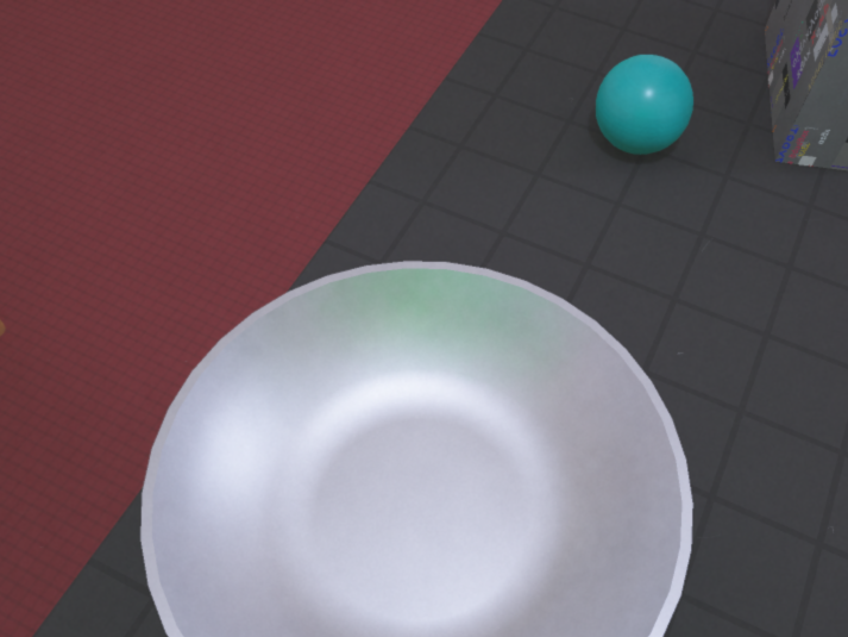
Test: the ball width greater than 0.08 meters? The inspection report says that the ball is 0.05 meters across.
No

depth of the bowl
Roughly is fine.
0.35 meters.

